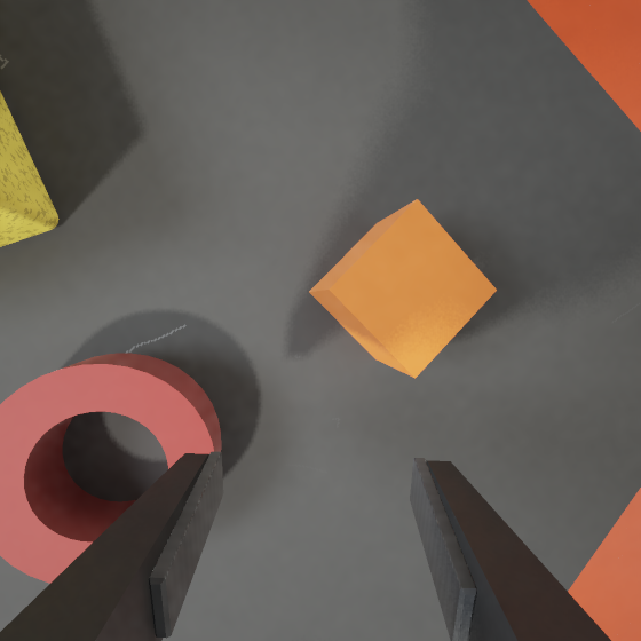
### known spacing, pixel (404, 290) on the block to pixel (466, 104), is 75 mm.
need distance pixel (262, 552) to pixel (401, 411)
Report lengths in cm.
6.2 cm

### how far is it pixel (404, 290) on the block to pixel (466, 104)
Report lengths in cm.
7.5 cm

